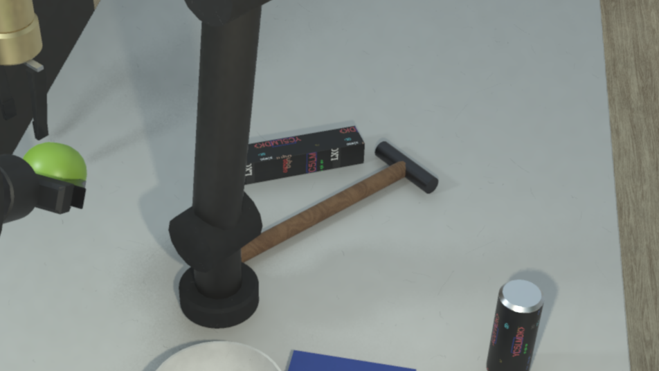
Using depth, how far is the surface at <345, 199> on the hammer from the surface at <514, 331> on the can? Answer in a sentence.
The surface at <345, 199> on the hammer and the surface at <514, 331> on the can are 0.38 m apart.
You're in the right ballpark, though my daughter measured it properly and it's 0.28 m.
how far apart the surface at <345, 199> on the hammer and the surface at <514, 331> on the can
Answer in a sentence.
Measured in 3D, the distance from the surface at <345, 199> on the hammer to the surface at <514, 331> on the can is 0.28 m.
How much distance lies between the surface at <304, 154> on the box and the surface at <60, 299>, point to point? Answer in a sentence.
The segment joining the surface at <304, 154> on the box and the surface at <60, 299> has a length of 0.3 m.
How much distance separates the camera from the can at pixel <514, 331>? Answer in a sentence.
The depth of the can at pixel <514, 331> is 0.96 m.
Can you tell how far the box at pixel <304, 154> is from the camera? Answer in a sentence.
The box at pixel <304, 154> has a depth from the camera of 1.22 m.
